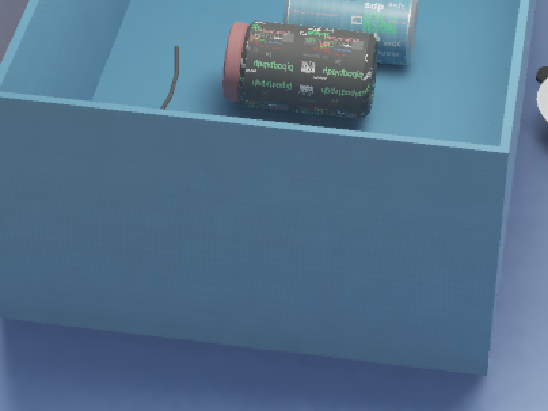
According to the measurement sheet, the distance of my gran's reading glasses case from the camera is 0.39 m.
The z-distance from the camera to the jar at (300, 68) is 2.16 m.
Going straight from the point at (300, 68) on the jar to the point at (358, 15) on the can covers 0.11 m.
